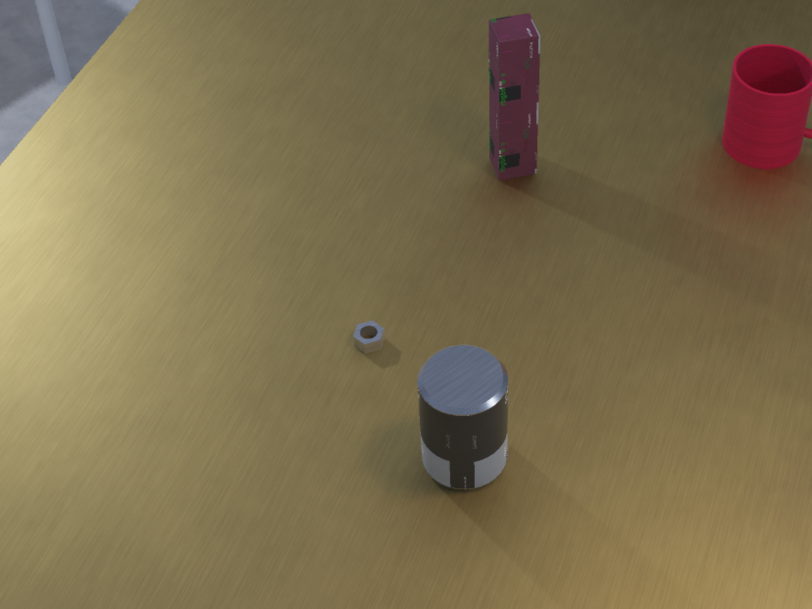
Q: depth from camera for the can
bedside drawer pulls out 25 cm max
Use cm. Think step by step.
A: Actual size ≈ 7.1 cm
Endpoints: (420, 417), (507, 417)
Apparent size = 507 - 420 = 87 px
Focal length ≈ 1460 px
Distance from the camera = focal length * actual size / apparent size = 1460 * 7.1 / 87 = 119.1 cm
